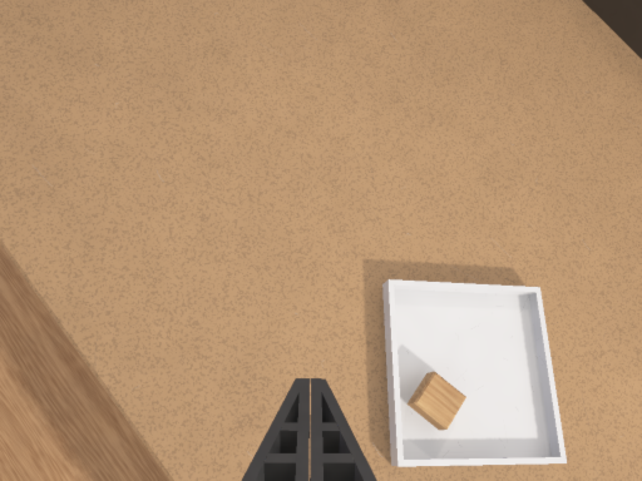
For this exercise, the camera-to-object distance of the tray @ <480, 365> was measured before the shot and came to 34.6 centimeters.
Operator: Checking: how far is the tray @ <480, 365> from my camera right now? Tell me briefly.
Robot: Based on your figure, 34.6 centimeters.
